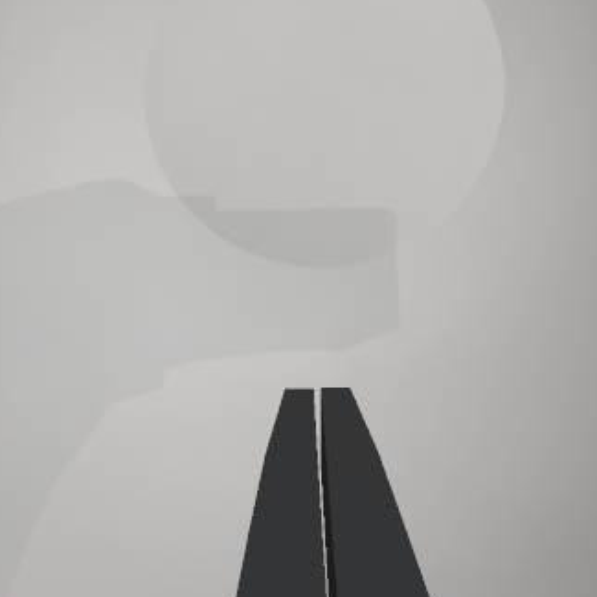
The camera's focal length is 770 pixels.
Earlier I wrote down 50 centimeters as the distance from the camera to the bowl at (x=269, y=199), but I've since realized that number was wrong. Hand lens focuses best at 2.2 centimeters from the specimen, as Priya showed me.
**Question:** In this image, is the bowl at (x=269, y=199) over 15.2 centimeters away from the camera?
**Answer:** yes

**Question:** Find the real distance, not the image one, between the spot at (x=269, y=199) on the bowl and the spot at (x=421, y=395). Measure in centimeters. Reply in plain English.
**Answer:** 6.2 centimeters

